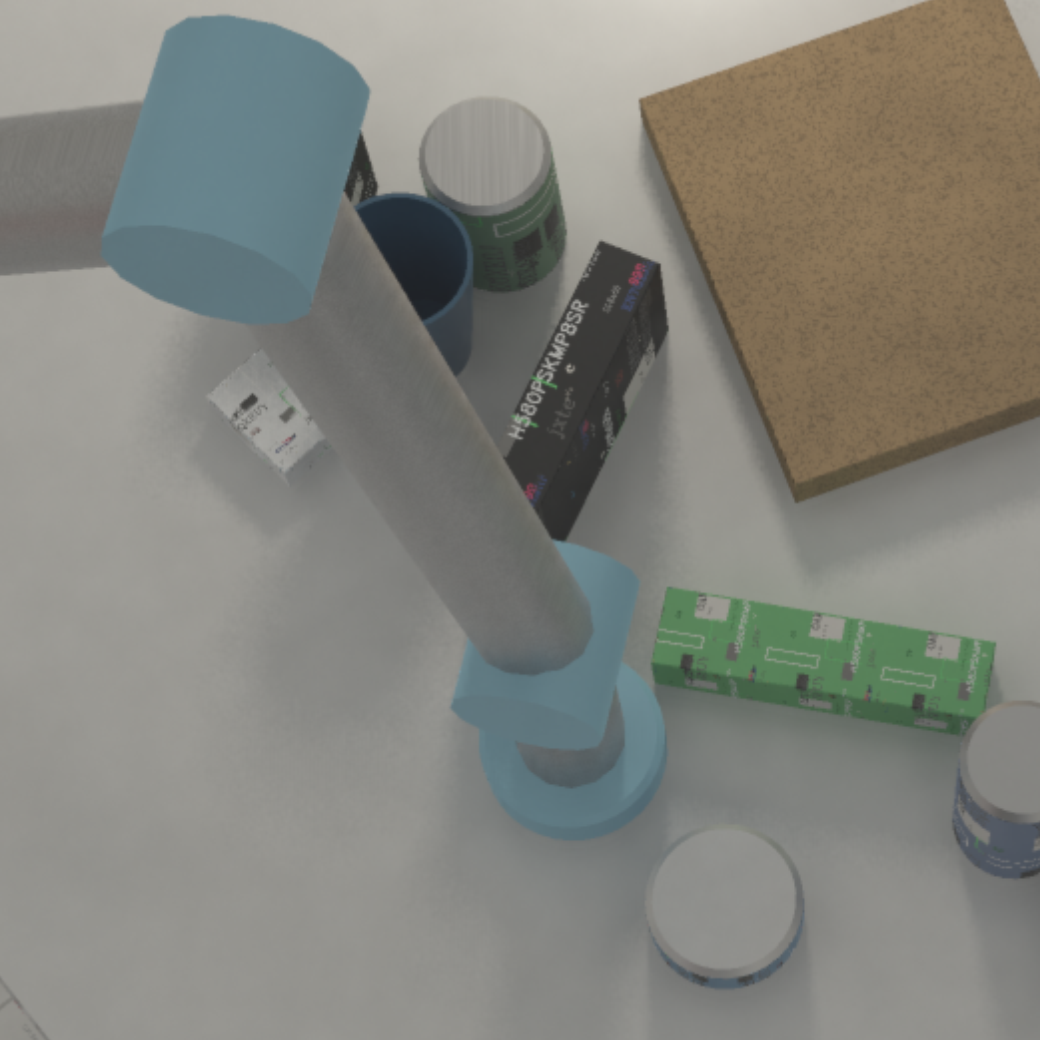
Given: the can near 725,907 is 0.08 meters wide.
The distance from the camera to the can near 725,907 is 1.67 meters.
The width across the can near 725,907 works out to 0.08 meters.
